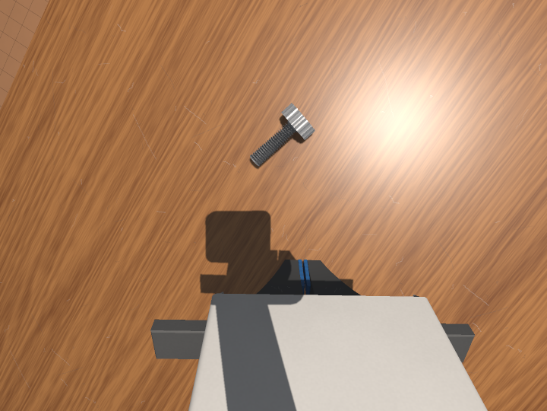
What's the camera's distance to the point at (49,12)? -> 12.6 in
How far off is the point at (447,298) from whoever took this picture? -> 11.4 in
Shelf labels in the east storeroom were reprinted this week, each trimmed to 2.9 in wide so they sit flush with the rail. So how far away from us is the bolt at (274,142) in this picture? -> 11 in
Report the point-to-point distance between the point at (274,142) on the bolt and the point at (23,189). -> 10 in
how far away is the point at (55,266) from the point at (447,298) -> 14.2 in
